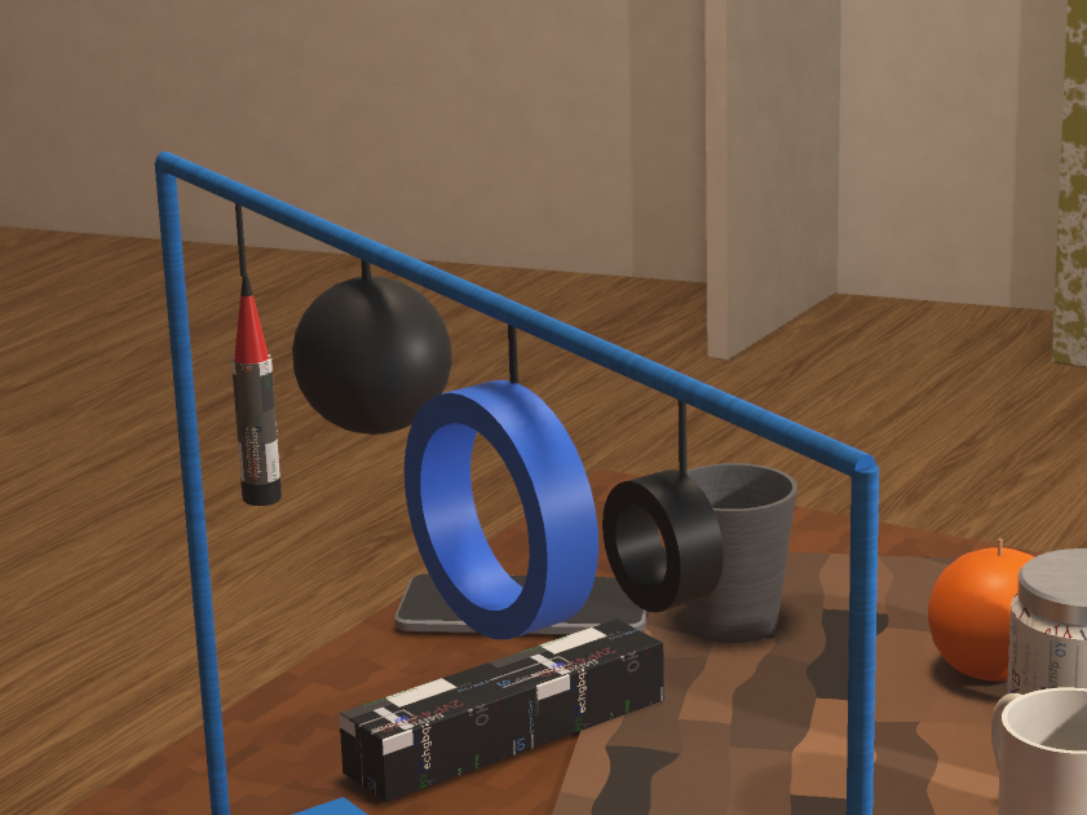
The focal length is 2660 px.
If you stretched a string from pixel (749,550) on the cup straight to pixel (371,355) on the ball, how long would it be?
542 millimeters or so.

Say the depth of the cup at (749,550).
Roughly 1613 millimeters from the viewpoint.

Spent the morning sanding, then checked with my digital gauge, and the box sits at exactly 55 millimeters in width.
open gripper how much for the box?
It's 55 millimeters.

